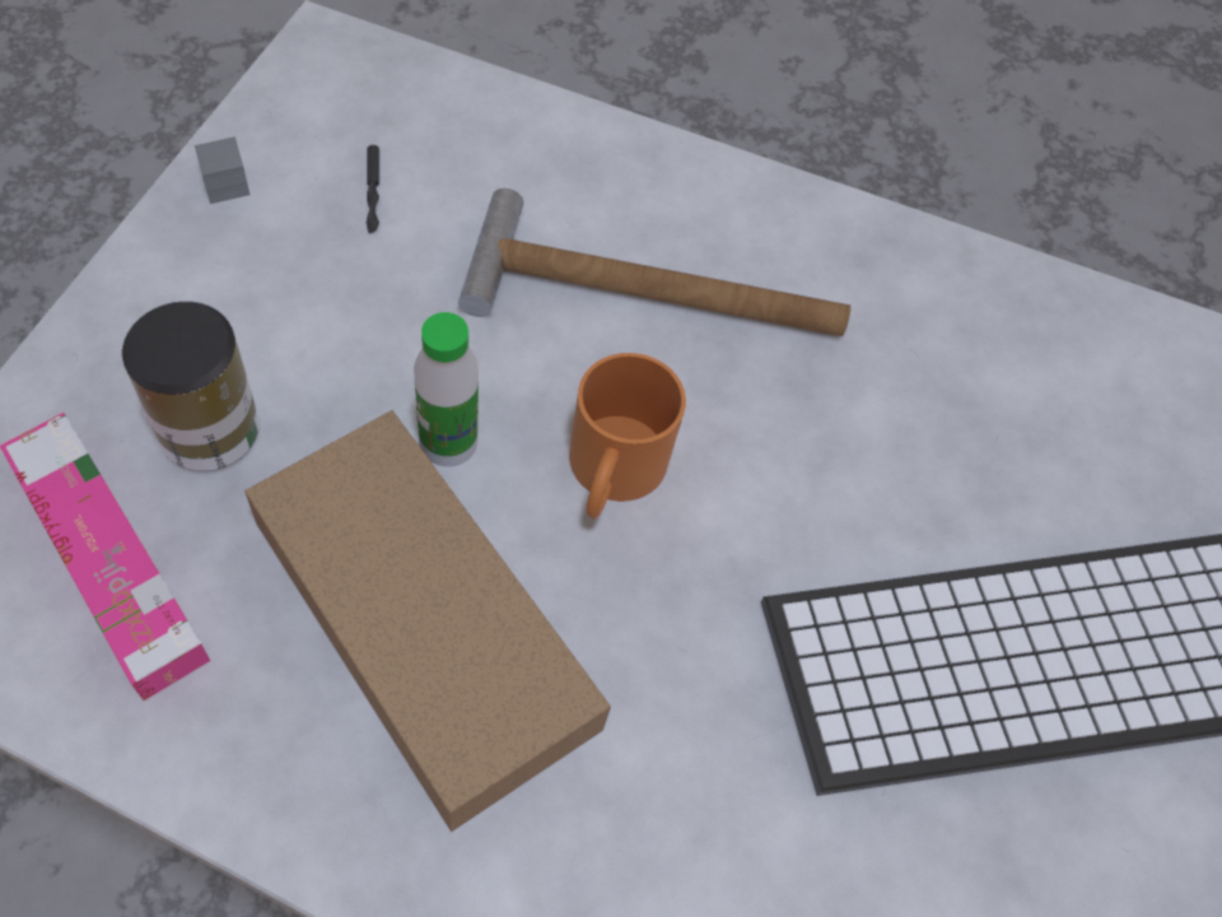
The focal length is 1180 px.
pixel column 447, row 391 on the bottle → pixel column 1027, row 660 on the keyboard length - 40.9 centimeters
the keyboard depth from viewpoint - 75.2 centimeters
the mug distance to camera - 85.5 centimeters
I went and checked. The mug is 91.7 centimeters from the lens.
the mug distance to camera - 91.7 centimeters
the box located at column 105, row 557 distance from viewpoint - 83.2 centimeters
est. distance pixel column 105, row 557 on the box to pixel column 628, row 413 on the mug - 40.5 centimeters
